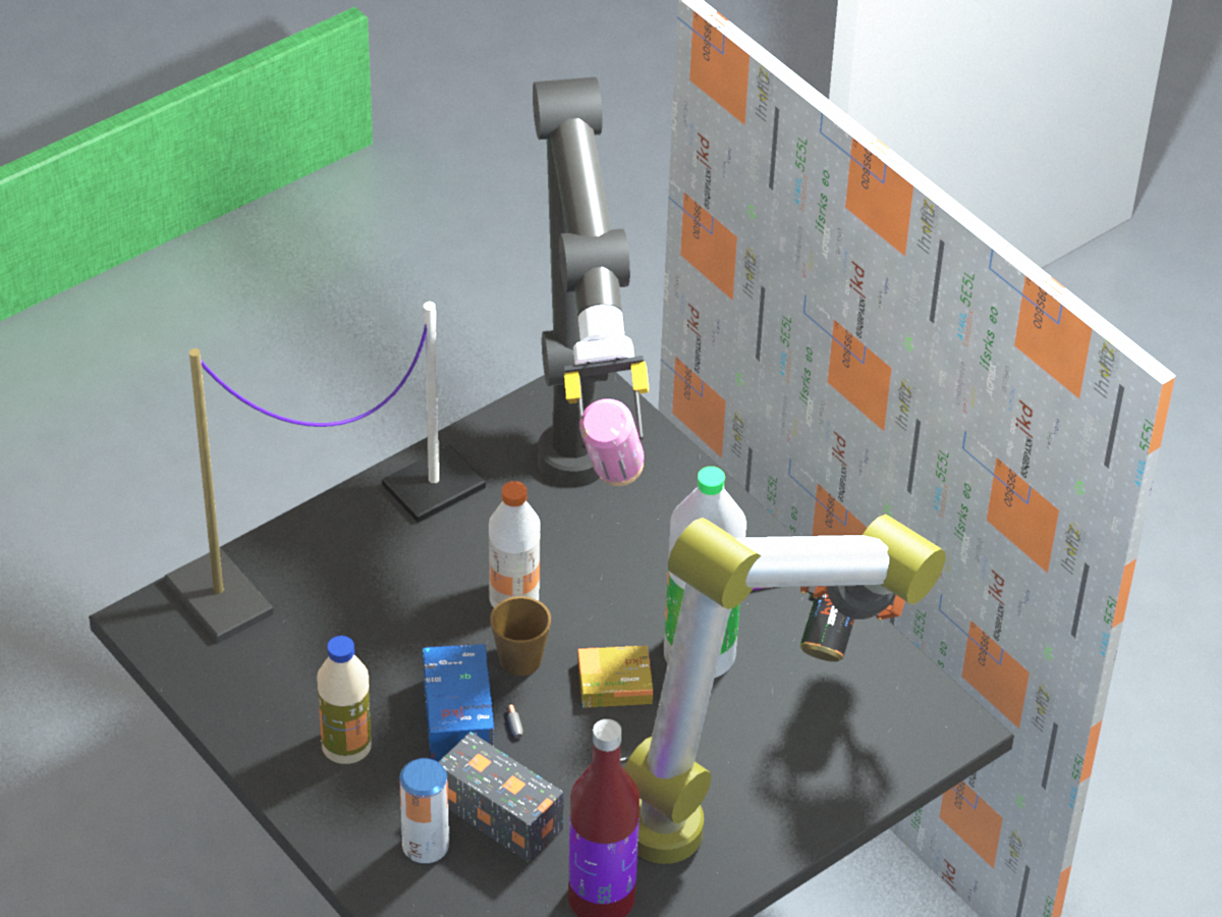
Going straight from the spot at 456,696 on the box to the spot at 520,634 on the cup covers 0.16 m.
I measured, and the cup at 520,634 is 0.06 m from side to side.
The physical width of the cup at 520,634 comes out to 0.06 m.
